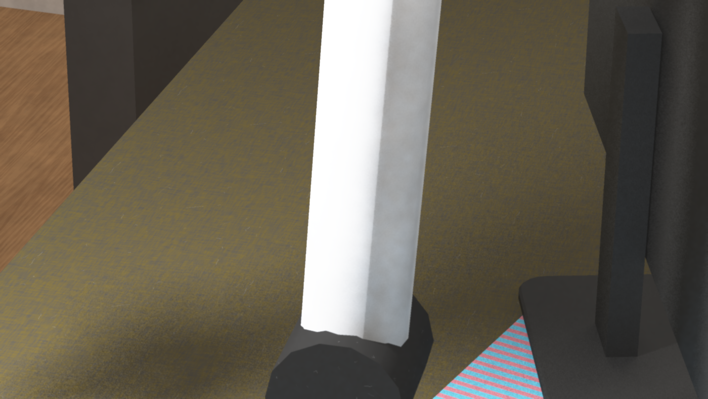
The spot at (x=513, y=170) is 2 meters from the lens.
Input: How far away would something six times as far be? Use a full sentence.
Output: It works out to 12 meters.
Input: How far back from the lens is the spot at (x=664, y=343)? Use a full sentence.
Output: The spot at (x=664, y=343) has a depth from the camera of 1.69 meters.
